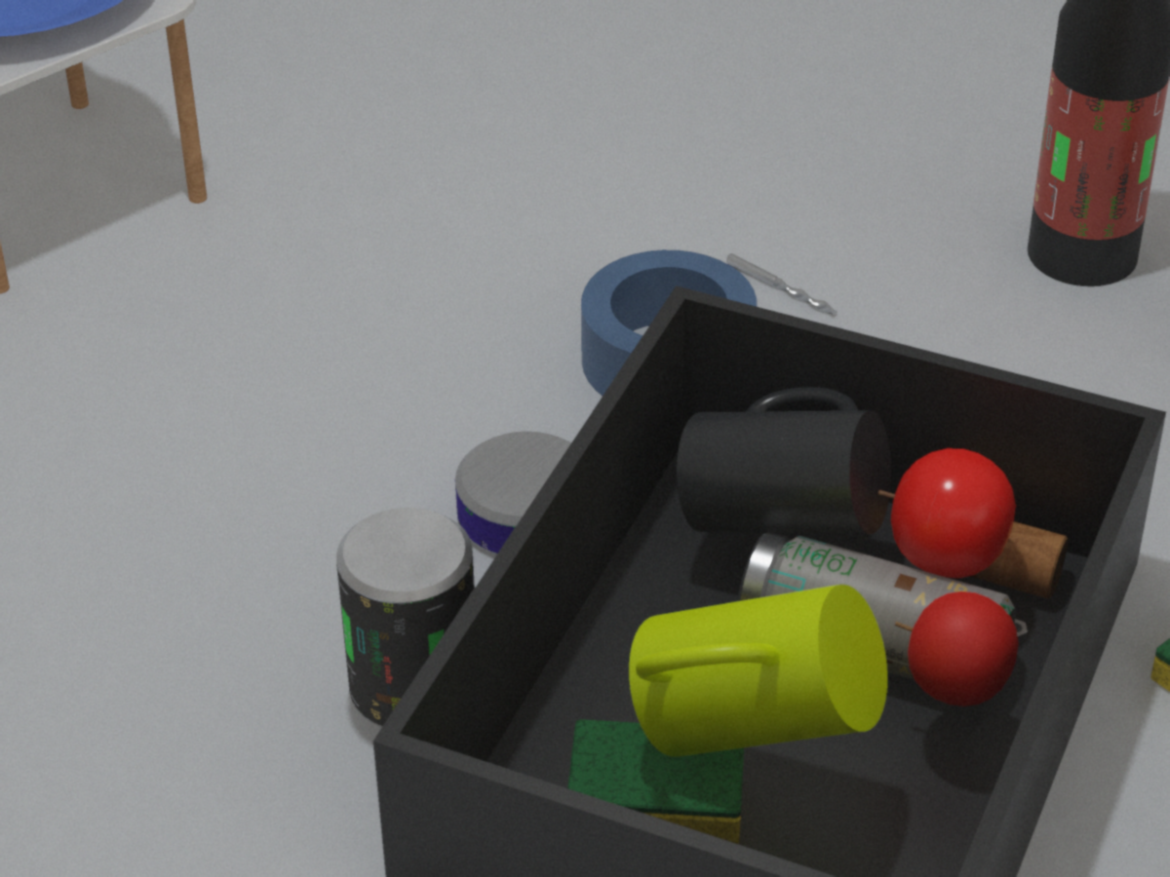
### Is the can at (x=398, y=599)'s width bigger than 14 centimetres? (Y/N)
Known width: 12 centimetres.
N

